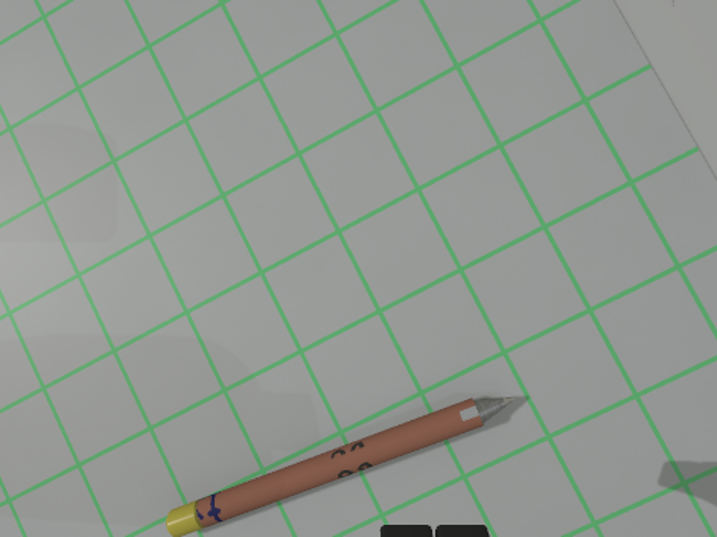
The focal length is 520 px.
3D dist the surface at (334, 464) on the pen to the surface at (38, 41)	17 centimeters
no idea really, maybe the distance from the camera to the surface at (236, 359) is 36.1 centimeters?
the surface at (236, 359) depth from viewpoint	16.6 centimeters
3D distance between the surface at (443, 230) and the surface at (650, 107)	7 centimeters
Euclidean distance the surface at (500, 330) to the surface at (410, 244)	3.8 centimeters
